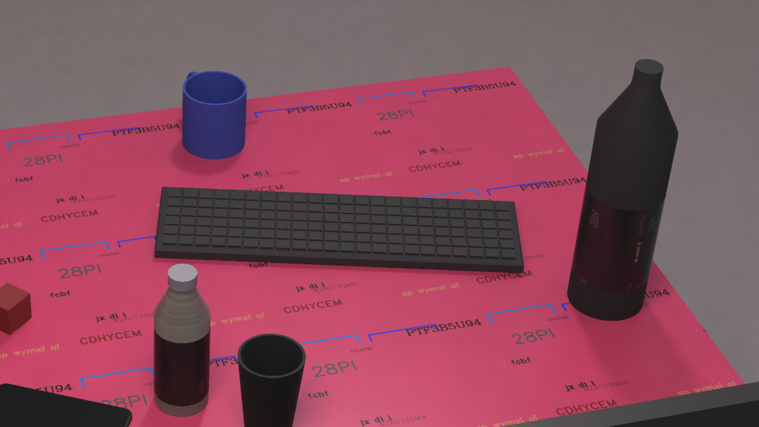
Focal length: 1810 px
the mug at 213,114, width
about 0.08m
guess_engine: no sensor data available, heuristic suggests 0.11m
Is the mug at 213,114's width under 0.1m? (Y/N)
Y
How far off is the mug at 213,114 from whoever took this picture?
about 2.26m
